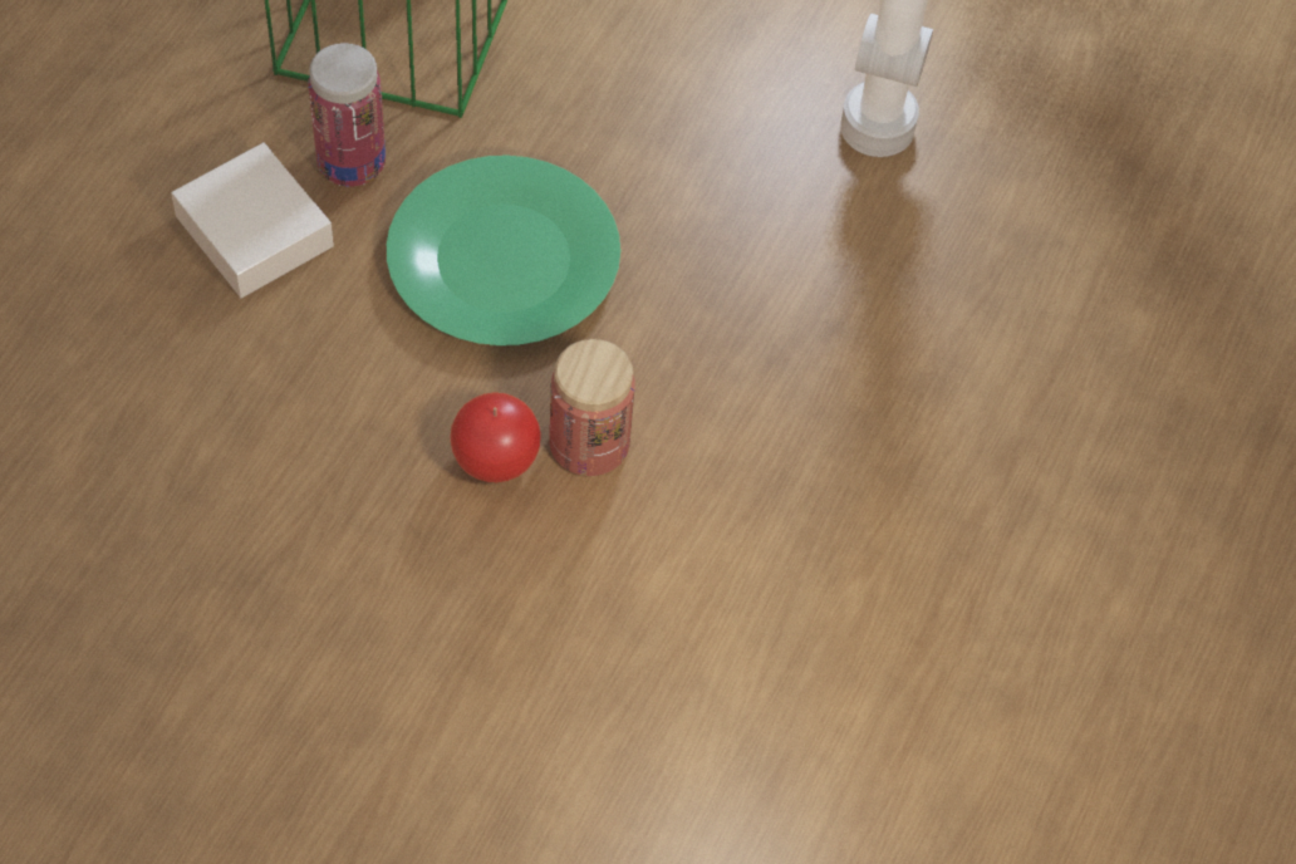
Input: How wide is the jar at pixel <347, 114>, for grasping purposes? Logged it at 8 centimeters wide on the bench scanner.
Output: 8 centimeters
